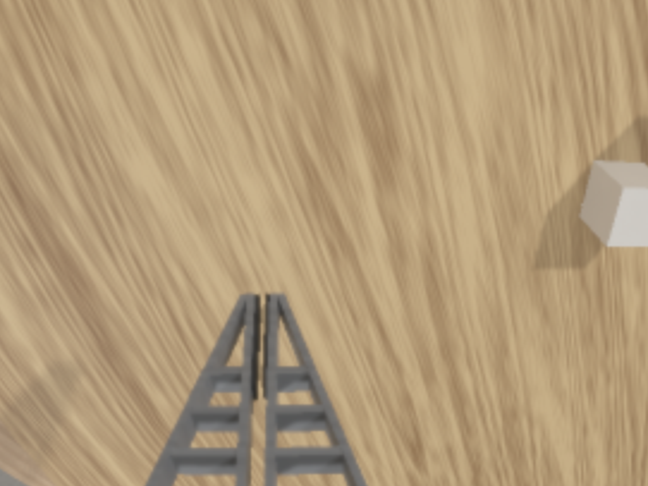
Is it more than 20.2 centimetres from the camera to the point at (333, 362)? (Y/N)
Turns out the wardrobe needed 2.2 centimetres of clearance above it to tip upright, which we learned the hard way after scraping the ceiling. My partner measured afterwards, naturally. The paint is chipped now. Y
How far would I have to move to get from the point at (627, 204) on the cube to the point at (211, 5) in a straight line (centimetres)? 14.5
